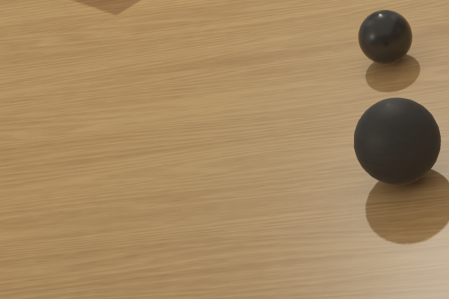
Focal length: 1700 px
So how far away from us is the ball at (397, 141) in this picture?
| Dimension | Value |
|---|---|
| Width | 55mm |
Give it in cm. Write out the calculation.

True span ≈ 5.5 cm (your figure)
Edge pixels: (354, 141), (440, 141)
Span in pixels = 440 - 354 = 86 px
Distance = focal length * true span / span in pixels = 1700 * 5.5 / 86 = 108.7 cm
